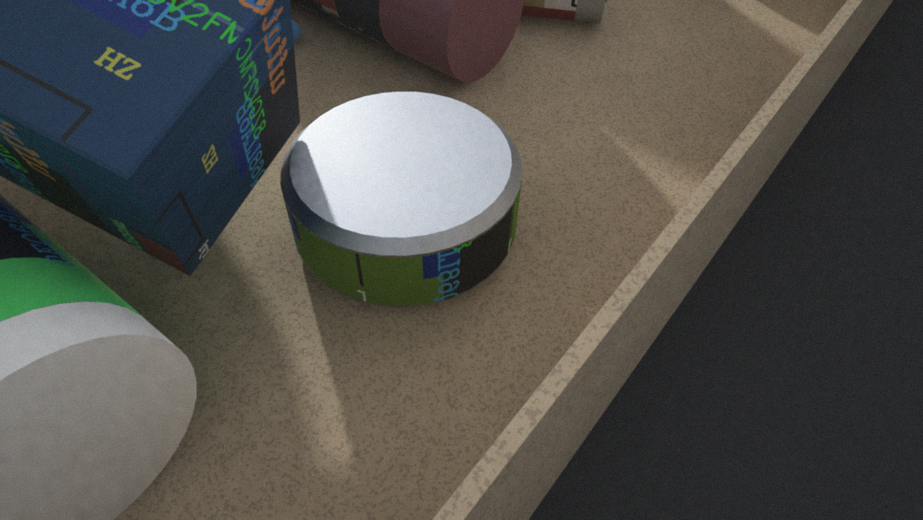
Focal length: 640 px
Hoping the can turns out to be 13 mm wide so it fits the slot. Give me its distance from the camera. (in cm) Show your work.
Physical size ≈ 7.8 cm
Opposite edges: (284, 199), (519, 199)
Size in pixels = 519 − 284 = 235 px
Distance = focal length × physical size / size in pixels = 640 × 7.8 / 235 = 21.2 cm
